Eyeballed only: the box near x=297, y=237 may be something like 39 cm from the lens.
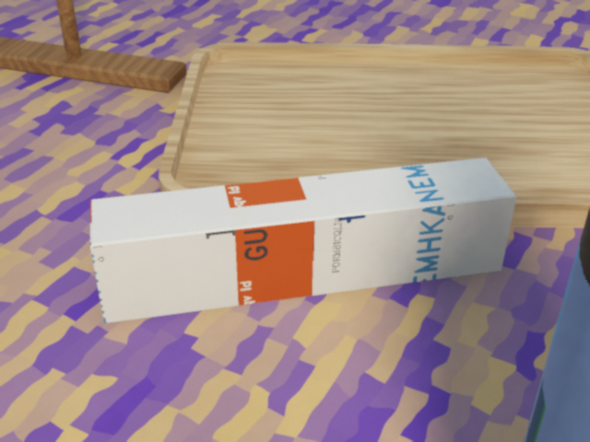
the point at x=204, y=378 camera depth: 33 cm
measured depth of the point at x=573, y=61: 57 cm
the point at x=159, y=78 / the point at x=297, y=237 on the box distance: 23 cm
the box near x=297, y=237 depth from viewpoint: 35 cm
